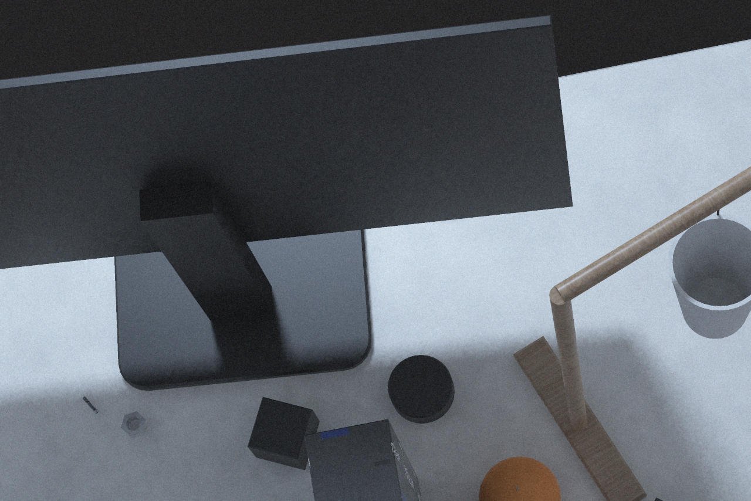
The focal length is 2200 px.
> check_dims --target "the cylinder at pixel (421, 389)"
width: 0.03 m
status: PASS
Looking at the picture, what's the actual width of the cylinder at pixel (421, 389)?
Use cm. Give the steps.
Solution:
True size ~ 3.0 cm (given)
No estimate is needed, so the answer is 3.0 cm.
